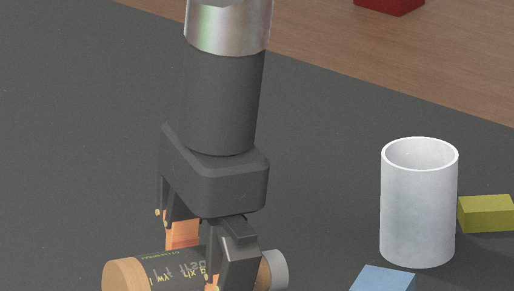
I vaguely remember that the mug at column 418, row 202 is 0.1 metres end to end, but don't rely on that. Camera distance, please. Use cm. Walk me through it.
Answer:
Real size ≈ 11.3 cm
Edge pixels: (416, 268), (420, 136)
Size in the image = √((420 - 416)² + (268 - 136)²) = 132 px
Focal length ≈ 1620 px
Depth = focal length × real size / size in the image = 1620 × 11.3 / 132 = 138.7 cm
